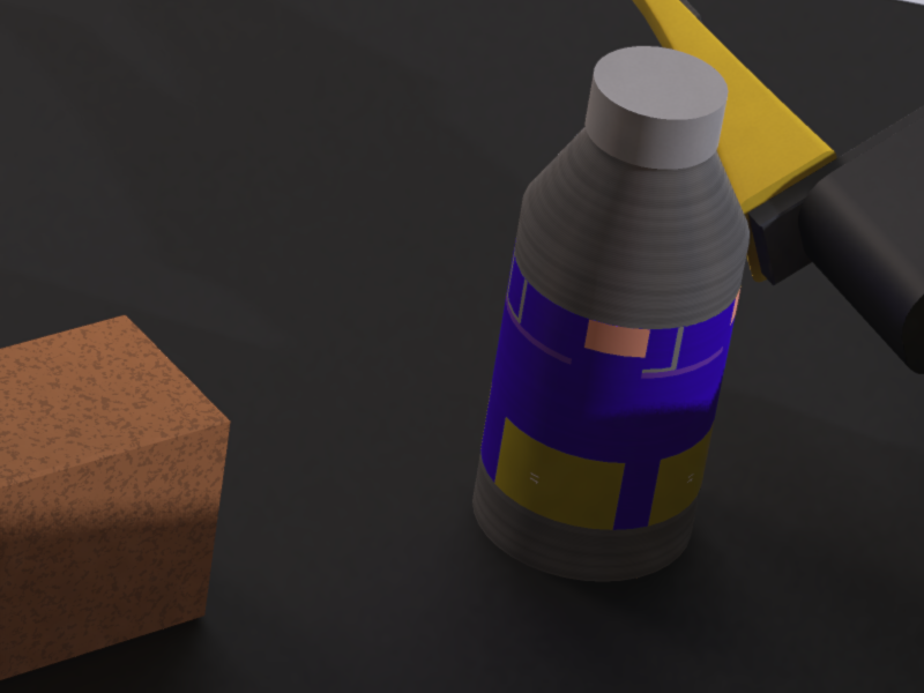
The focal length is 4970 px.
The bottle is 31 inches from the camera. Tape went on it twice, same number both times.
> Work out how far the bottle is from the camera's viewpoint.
31 inches.
